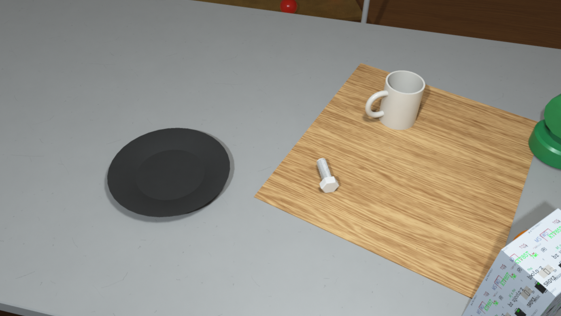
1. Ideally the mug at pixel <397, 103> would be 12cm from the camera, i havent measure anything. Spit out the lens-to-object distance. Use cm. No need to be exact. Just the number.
83
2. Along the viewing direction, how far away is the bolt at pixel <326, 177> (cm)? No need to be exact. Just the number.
77
